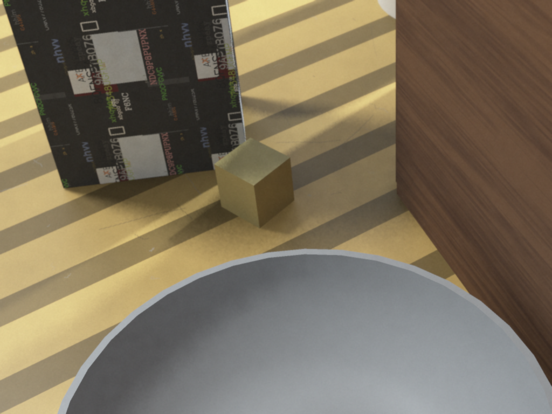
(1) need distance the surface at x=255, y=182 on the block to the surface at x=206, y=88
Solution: roughly 5.4 centimeters
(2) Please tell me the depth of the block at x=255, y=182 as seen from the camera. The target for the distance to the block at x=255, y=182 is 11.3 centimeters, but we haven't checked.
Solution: roughly 41.1 centimeters
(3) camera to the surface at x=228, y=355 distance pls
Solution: roughly 35.6 centimeters
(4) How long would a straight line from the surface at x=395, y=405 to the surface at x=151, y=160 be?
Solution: roughly 18.5 centimeters
